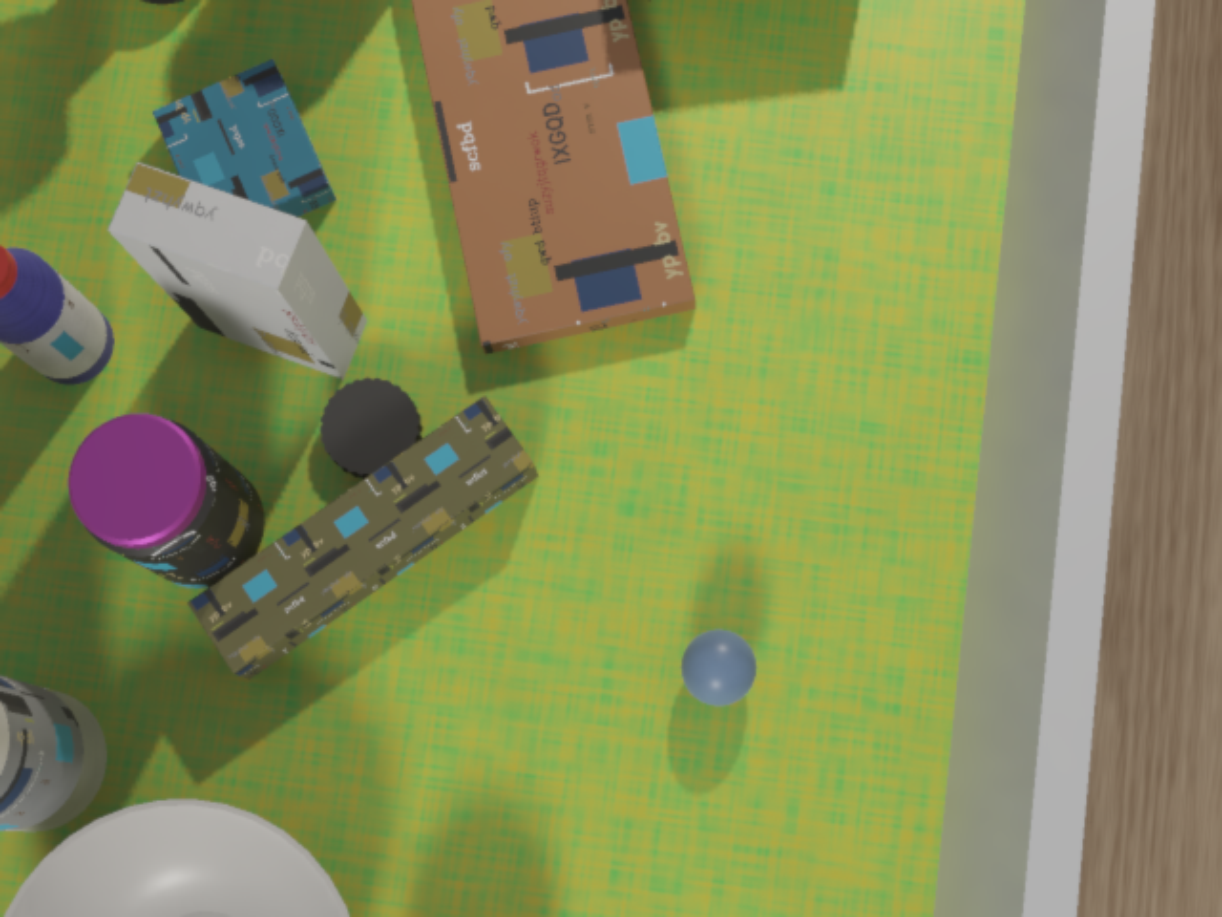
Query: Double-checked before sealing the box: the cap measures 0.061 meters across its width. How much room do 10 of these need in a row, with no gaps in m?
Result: 0.61 meters
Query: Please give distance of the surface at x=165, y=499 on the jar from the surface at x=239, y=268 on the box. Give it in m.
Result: approx. 0.132 meters
